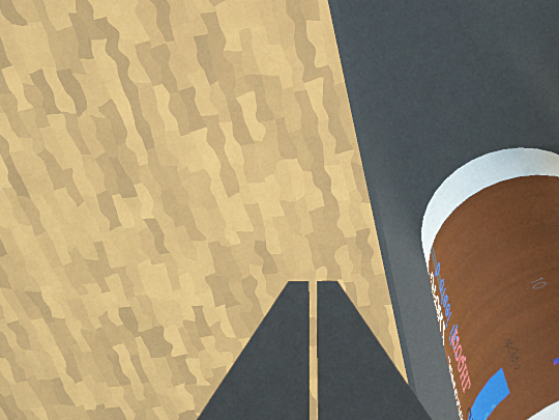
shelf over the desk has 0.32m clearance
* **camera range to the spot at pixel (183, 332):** 1.18m.
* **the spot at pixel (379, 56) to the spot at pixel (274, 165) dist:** 0.86m.
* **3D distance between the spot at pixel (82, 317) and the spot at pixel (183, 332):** 0.17m.
